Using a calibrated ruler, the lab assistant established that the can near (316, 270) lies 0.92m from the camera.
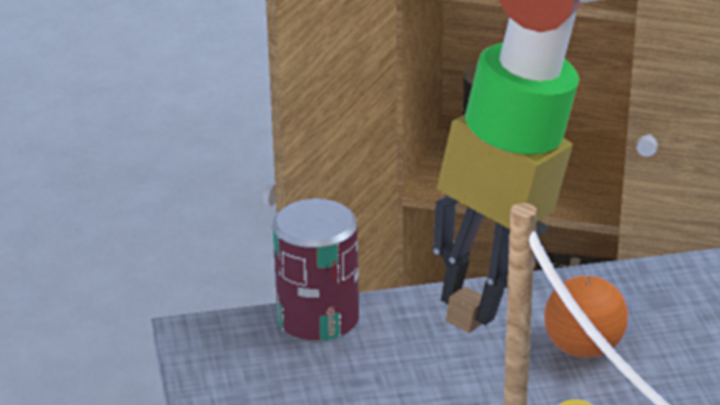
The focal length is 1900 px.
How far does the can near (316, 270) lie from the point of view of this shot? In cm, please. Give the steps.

Depth = 92.0 cm (as stated)
So the depth is 92.0 cm.
